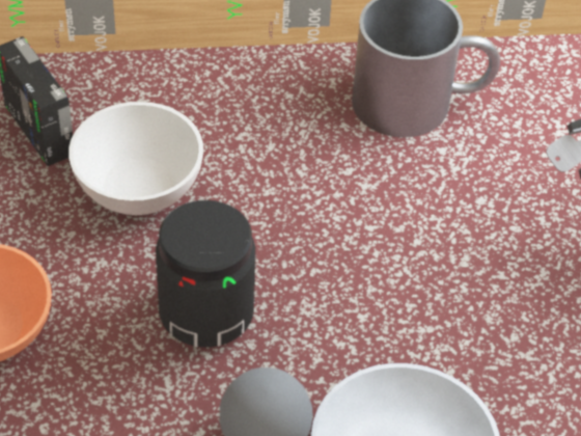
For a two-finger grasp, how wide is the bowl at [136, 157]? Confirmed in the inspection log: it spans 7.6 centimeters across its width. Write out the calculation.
True size = 7.6 cm (your figure)
Answer: 7.6 cm
